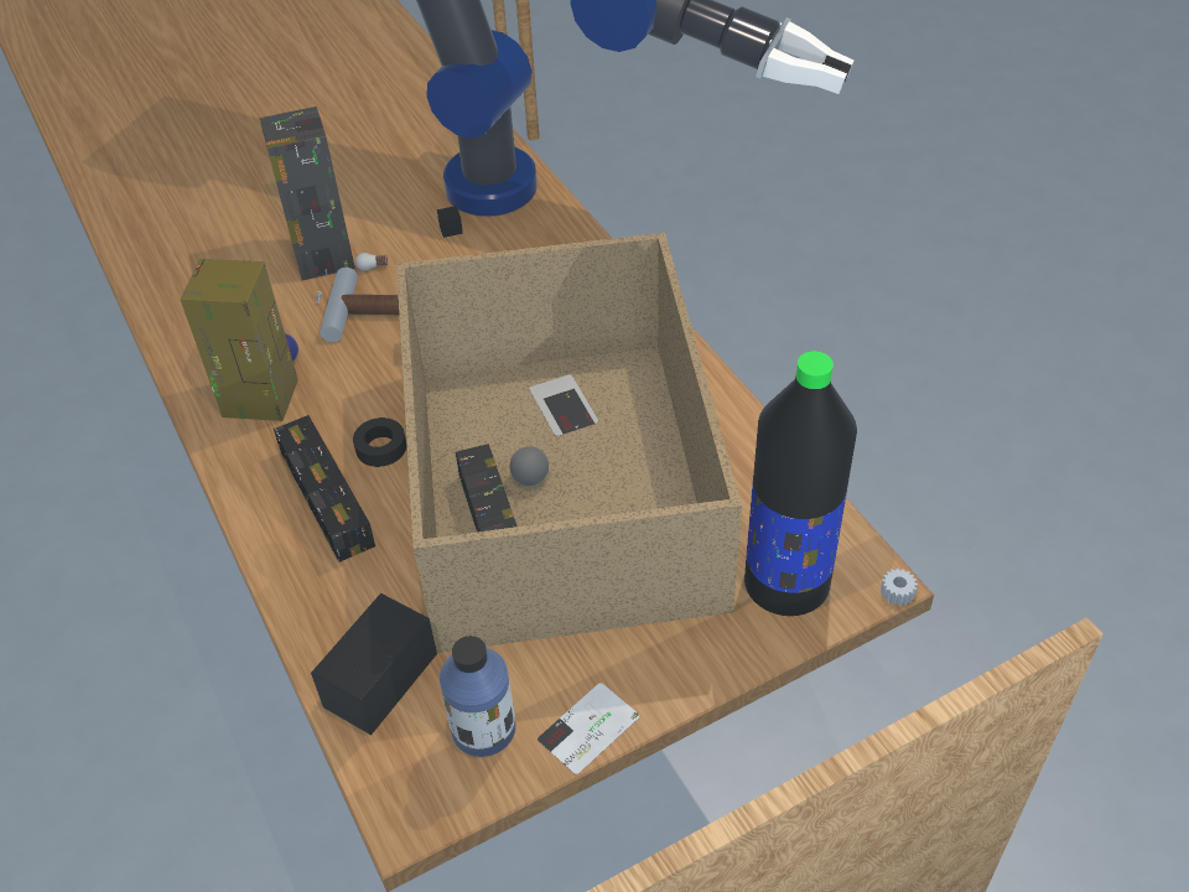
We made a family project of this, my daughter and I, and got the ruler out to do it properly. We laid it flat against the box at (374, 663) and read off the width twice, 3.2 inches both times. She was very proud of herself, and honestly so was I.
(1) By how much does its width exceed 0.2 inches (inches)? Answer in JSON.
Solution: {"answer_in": 3}
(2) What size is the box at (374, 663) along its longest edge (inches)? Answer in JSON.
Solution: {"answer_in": 4.8}
